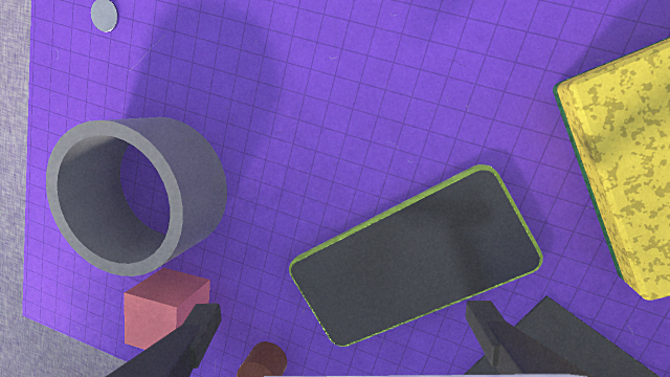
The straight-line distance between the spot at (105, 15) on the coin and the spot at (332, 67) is 0.153 m.
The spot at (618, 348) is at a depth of 0.21 m.
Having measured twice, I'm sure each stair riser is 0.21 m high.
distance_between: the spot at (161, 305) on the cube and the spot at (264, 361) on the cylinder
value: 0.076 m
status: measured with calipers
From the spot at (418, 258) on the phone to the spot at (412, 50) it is 0.118 m.
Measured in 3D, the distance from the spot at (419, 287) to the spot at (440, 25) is 0.149 m.
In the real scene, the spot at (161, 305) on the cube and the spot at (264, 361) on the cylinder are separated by 0.076 m, point to point.
